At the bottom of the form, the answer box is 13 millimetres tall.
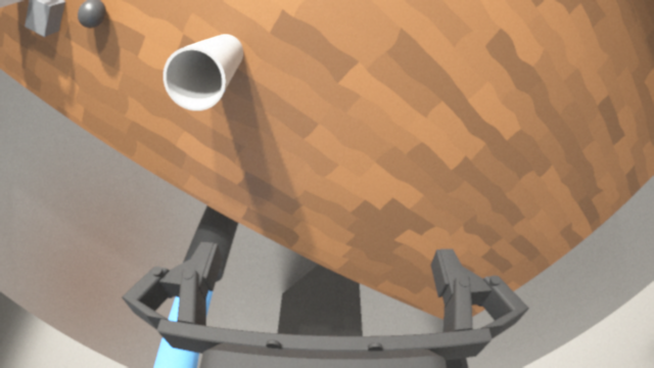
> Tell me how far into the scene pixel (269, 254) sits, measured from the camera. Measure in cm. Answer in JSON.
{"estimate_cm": 166.7}
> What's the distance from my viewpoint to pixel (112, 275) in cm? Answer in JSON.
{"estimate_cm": 189.9}
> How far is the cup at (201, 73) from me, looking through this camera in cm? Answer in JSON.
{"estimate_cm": 35.7}
